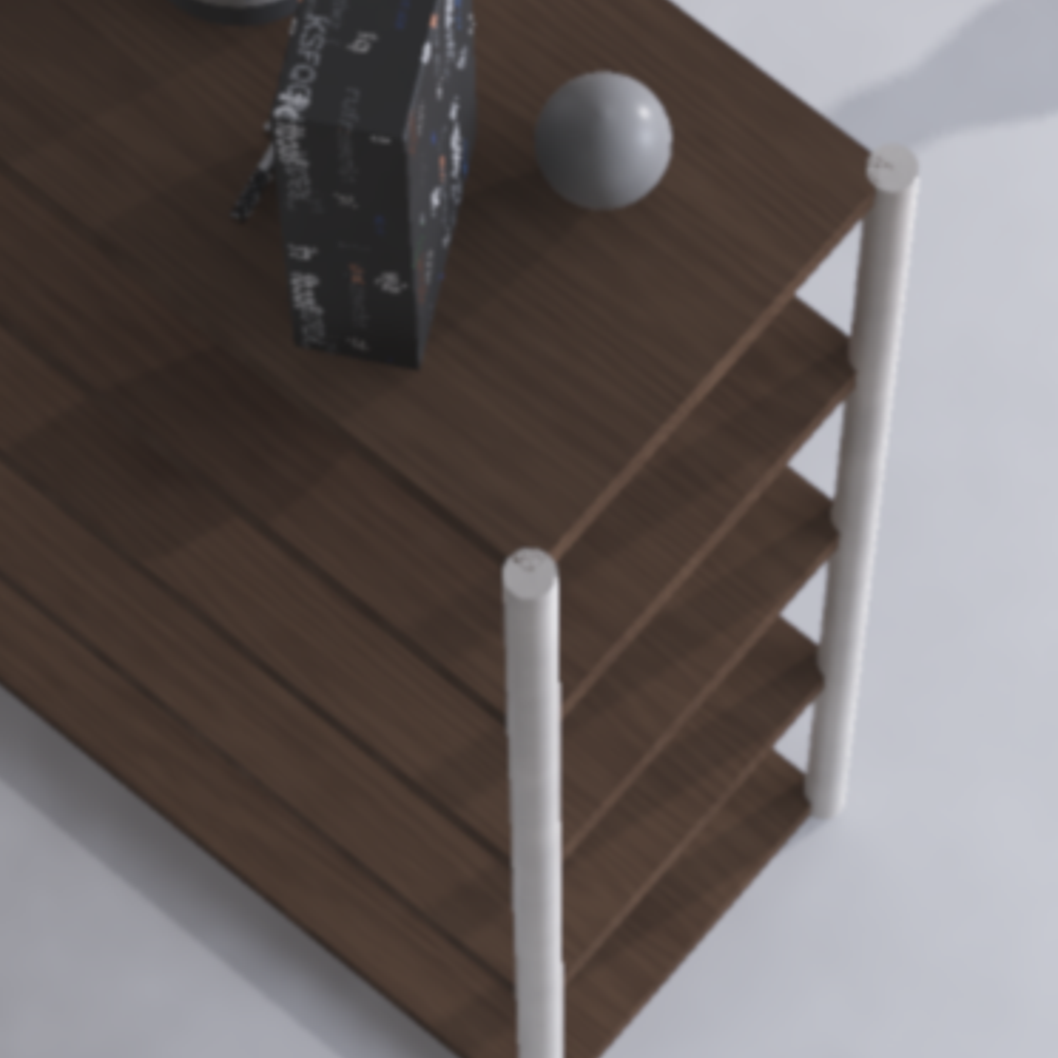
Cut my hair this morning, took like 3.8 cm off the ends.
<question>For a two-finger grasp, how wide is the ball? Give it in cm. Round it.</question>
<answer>The ball: about 4 cm.</answer>
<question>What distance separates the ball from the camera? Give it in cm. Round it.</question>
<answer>The ball sits about 205 cm away.</answer>
